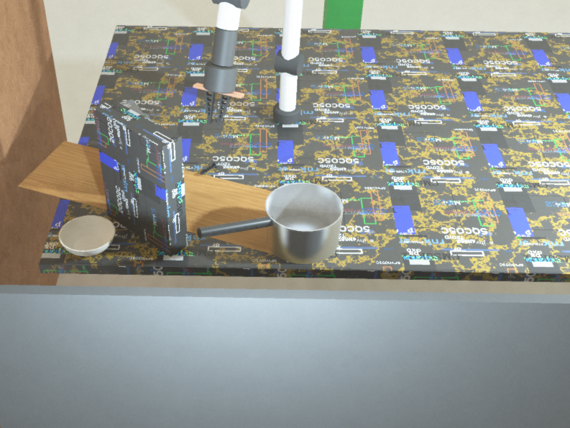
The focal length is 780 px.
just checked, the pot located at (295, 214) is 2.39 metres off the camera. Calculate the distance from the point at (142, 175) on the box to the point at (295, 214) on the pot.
The direct distance between the point at (142, 175) on the box and the point at (295, 214) on the pot works out to 0.51 metres.
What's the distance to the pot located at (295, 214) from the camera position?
Relative to the camera, the pot located at (295, 214) sits at a depth of 2.39 metres.
